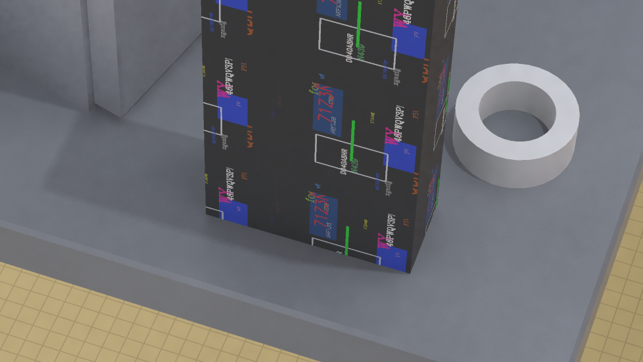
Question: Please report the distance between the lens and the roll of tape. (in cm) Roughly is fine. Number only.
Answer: 99

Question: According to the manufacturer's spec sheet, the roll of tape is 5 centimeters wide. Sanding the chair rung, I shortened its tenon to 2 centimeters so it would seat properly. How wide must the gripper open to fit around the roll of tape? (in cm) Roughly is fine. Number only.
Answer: 5

